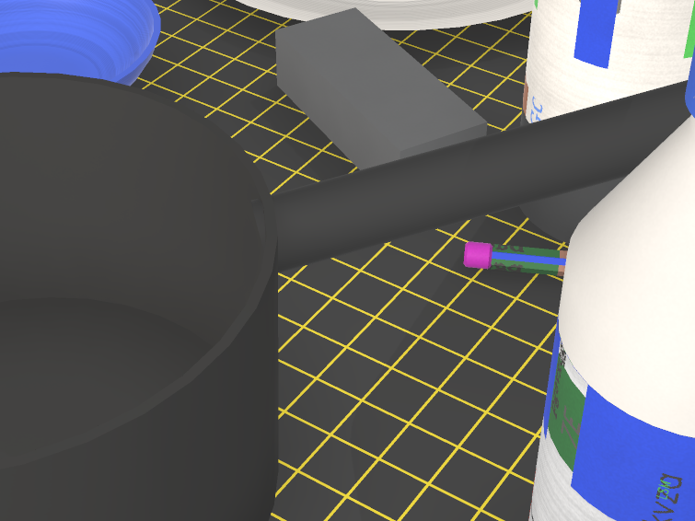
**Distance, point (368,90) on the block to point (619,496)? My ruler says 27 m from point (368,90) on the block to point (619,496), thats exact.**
Roughly 27 cm. The 27 m figure must have the wrong number or unit.

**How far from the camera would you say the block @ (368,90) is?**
About 53.8 cm

